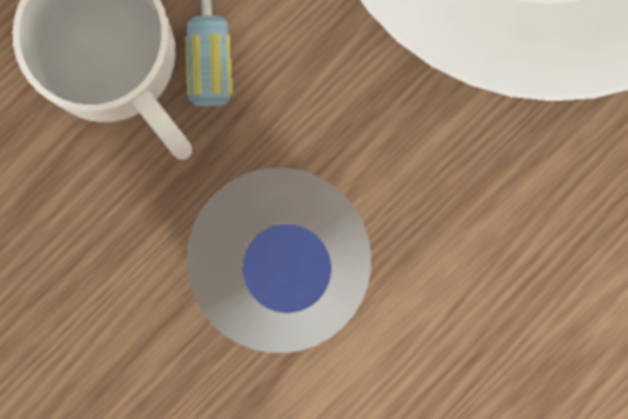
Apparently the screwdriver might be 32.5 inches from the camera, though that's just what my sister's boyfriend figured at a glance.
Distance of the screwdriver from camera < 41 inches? Yes
